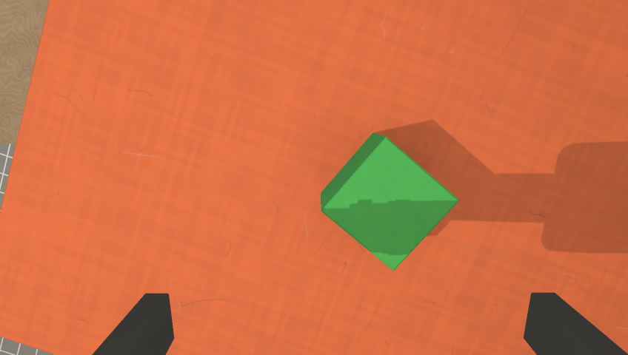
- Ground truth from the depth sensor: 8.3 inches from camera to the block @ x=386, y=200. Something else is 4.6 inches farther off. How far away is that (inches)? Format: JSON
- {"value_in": 12.9}
